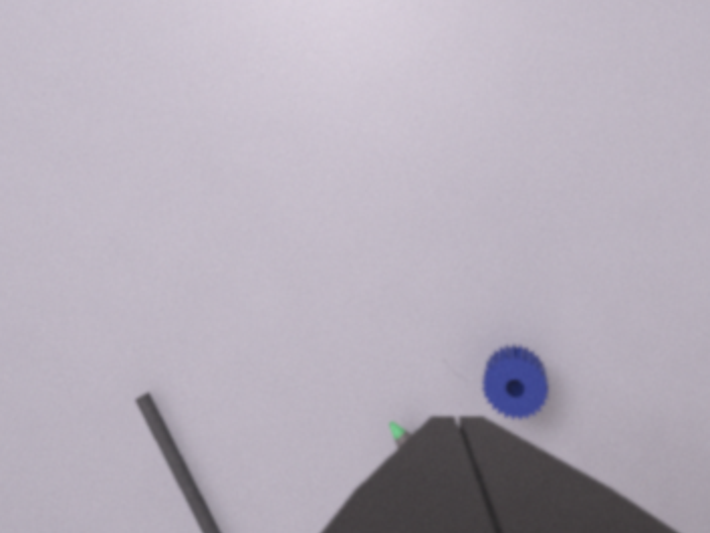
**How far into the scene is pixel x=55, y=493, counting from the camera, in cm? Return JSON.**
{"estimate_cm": 24.9}

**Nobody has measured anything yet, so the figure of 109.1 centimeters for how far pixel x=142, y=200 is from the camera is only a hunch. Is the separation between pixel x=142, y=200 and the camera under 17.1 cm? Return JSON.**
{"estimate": false}

